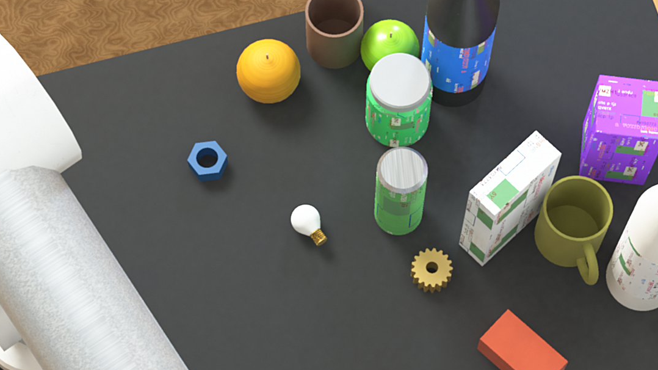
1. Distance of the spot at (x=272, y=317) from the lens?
1.79 metres.
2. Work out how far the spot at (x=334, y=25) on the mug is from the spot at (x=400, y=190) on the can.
0.3 metres.
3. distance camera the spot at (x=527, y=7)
1.92 metres.
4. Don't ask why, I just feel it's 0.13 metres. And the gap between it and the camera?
1.92 metres.
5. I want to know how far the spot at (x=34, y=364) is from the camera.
1.73 metres.
